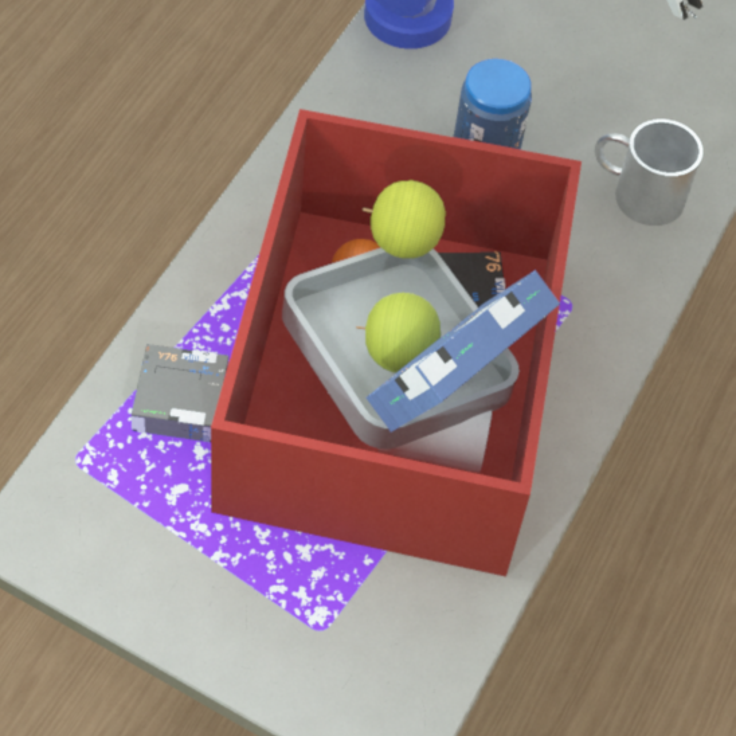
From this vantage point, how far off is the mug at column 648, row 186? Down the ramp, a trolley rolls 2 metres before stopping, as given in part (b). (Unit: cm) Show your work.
Real size ≈ 9.3 cm
Endpoints: (619, 184), (700, 160)
Size in the image = √((700 − 619)² + (184 − 160)²) = 84 px
Focal length ≈ 1840 px
Distance = focal length × real size ÷ size in the image = 1840 × 9.3 ÷ 84 = 203.7 cm
